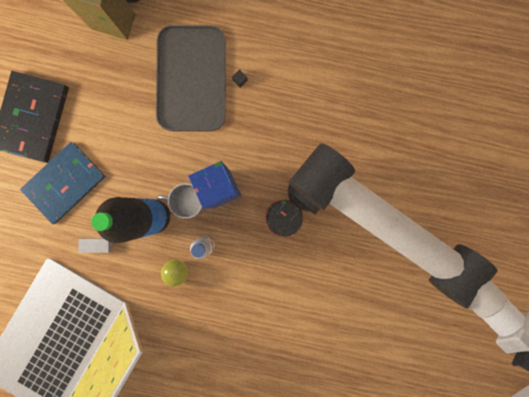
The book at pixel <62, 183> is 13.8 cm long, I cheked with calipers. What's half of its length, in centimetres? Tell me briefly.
Going by the figure you gave, it's 6.9 cm.
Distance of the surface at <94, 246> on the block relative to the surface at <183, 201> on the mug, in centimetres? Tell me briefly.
It comes to 18.7 cm.
